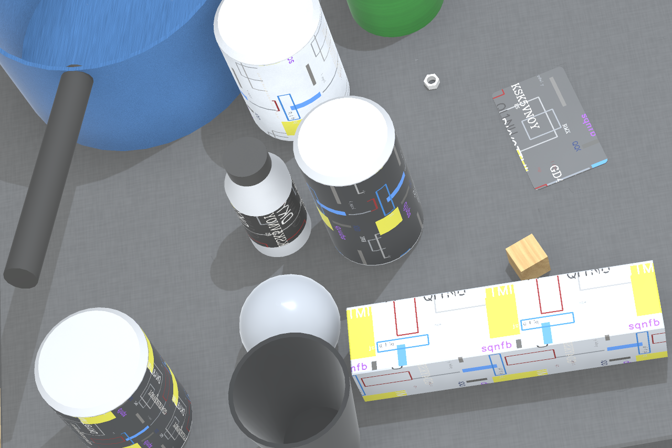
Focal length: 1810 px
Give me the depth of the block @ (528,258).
Approx. 46.9 inches.
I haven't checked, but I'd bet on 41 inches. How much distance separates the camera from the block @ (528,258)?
Approx. 46.9 inches.
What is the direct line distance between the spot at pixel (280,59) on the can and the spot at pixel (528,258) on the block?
Approx. 8.3 inches.
